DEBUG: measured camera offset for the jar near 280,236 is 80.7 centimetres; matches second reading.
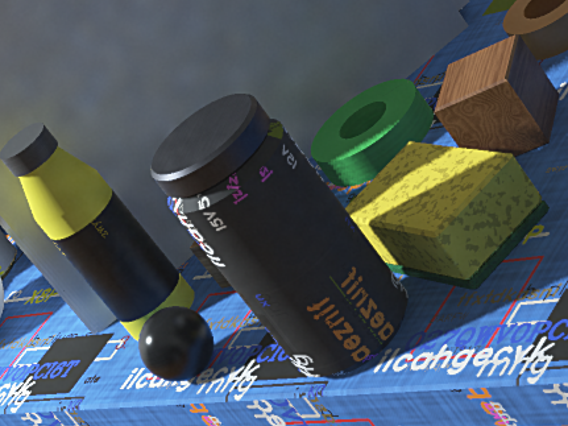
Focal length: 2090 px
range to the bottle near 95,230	94.6 centimetres
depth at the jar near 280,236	80.7 centimetres
